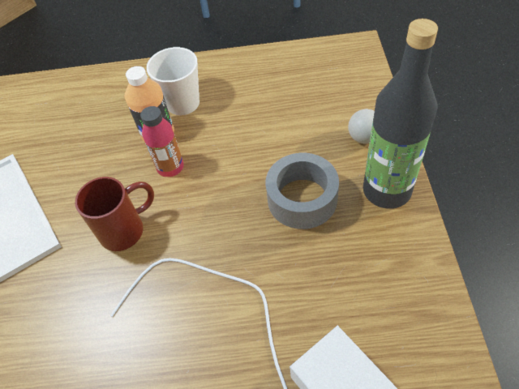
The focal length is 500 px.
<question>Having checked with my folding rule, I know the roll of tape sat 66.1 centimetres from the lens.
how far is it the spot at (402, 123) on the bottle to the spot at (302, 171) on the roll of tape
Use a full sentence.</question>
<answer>The 3D distance between the spot at (402, 123) on the bottle and the spot at (302, 171) on the roll of tape comes to 17.9 centimetres.</answer>
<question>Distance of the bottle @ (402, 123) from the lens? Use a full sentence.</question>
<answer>The bottle @ (402, 123) has a depth from the camera of 51.2 centimetres.</answer>
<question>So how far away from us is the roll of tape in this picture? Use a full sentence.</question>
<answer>Measured from the camera, the roll of tape is 66.1 centimetres away.</answer>
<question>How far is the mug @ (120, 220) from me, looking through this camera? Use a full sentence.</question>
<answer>The z-distance from the camera to the mug @ (120, 220) is 59.2 centimetres.</answer>
